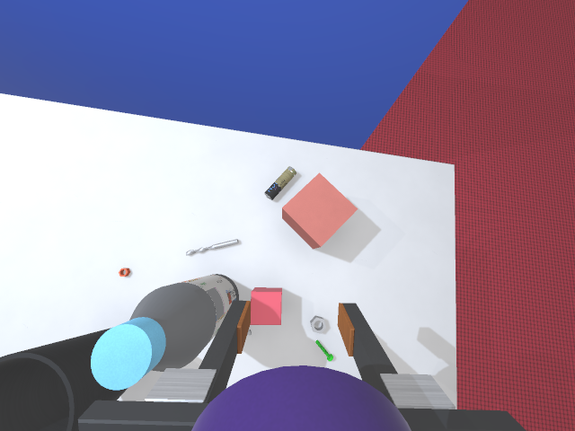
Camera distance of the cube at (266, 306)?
The camera is 21.9 cm from the cube at (266, 306).
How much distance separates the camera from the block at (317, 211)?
Around 21.7 cm.
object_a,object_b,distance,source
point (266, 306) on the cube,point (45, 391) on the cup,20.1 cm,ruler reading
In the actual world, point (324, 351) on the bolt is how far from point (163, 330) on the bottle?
18.6 cm
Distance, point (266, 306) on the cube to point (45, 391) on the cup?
I get 20.1 cm.
